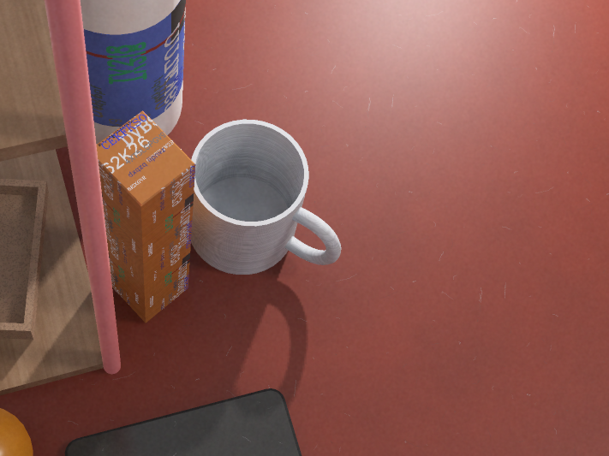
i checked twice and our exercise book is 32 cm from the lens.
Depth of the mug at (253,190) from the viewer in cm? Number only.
82
